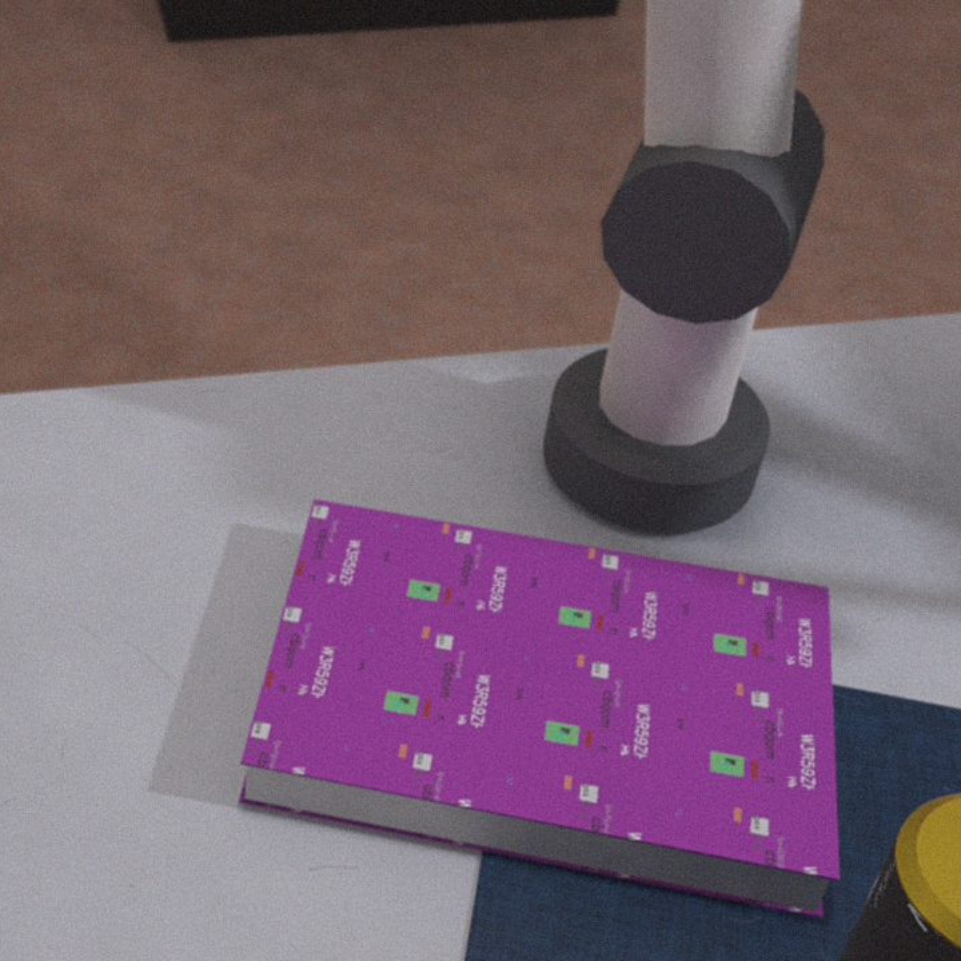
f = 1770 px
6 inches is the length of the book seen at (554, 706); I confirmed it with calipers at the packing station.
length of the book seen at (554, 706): 6 inches.
